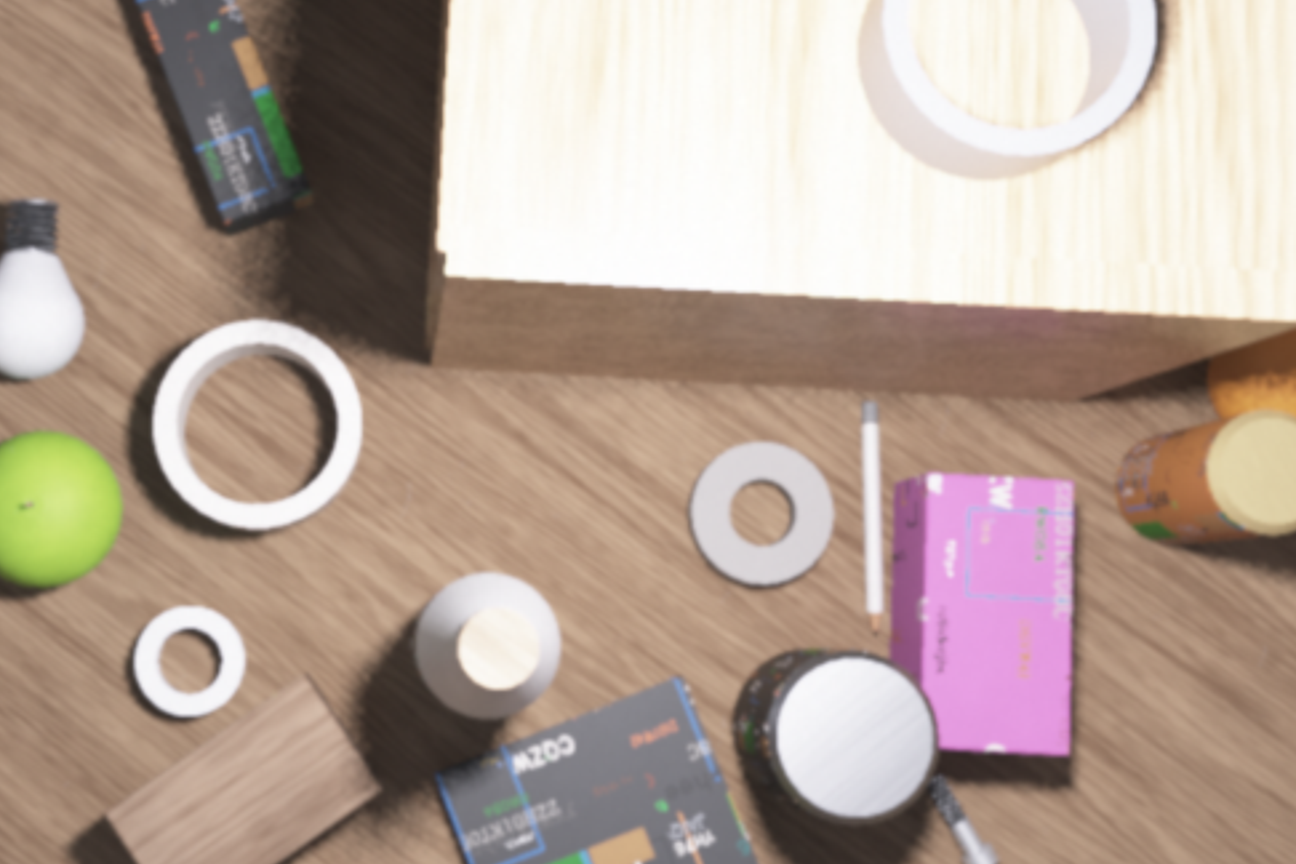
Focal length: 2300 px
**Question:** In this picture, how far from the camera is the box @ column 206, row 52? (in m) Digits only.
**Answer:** 1.088

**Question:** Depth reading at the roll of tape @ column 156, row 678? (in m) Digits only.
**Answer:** 1.071

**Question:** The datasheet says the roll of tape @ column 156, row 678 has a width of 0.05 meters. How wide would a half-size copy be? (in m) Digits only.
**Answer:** 0.025

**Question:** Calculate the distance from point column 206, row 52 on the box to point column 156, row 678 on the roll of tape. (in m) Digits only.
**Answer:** 0.297

